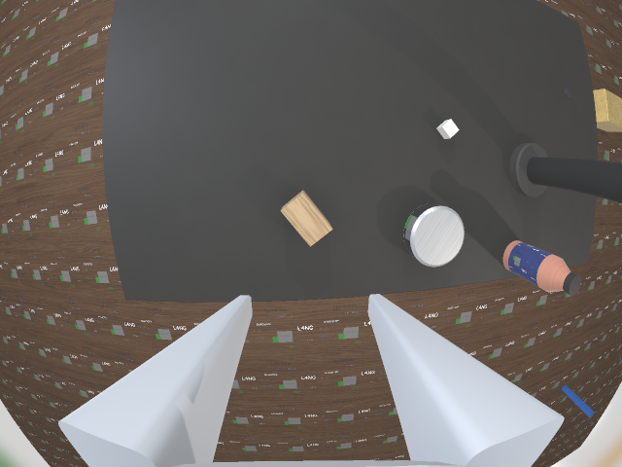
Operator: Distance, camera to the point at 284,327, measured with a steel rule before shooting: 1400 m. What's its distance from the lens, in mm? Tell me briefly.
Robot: I think there's been a mix-up: it looks like 1423mm, not 1400 m.
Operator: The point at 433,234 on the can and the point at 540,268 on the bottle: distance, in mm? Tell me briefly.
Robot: It comes to 178mm.
